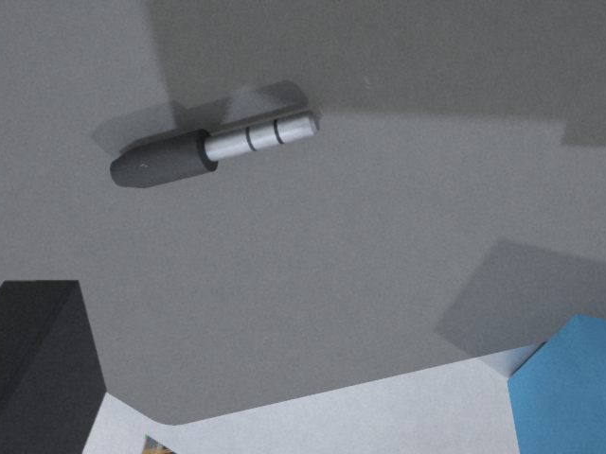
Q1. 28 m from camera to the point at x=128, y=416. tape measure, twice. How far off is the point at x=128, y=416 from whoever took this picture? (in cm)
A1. I think there's been a mix-up: it looks like 28.4 cm, not 28 m.

